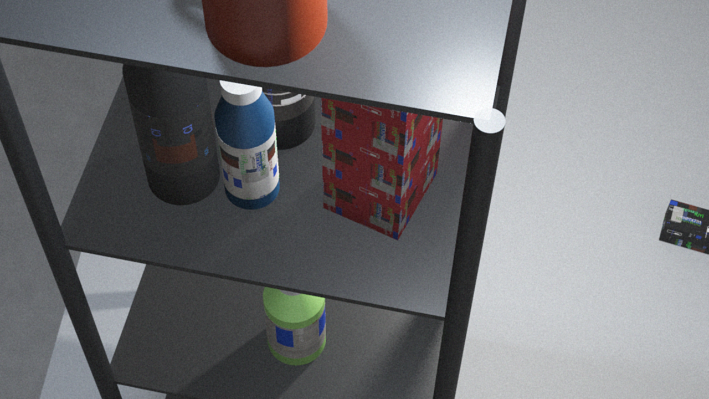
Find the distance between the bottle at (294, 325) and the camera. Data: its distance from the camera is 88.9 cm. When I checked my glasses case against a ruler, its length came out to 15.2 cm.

88.9 cm

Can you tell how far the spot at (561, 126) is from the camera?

133.5 cm

